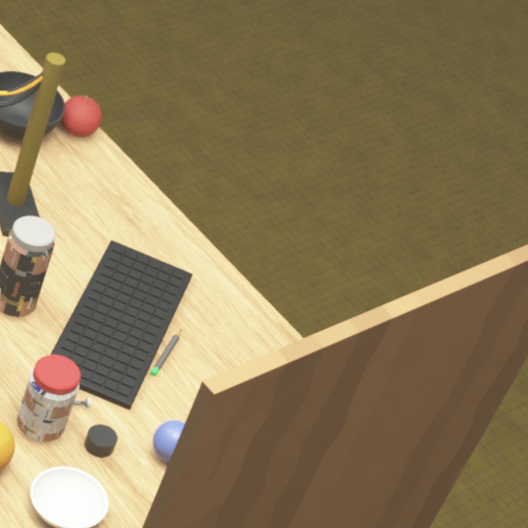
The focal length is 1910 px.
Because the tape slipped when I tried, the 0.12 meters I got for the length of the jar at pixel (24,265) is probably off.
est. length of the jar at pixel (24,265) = 0.15 meters.
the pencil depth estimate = 2.66 meters.
